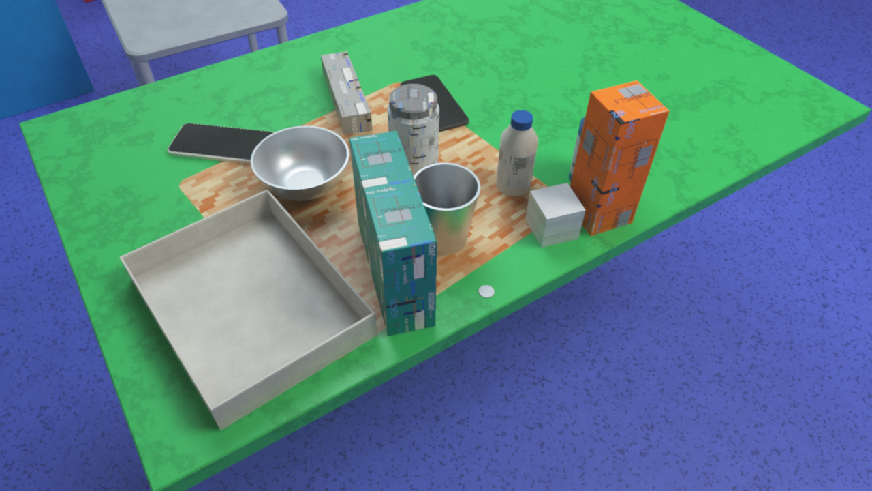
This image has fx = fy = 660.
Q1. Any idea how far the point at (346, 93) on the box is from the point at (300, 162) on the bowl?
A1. 15.5 cm

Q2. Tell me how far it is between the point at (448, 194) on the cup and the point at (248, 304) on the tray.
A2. 30.1 cm

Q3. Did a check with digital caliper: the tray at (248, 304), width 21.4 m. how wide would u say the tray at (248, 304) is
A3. I think there's been a mix-up: it looks like 21.4 cm, not 21.4 m.

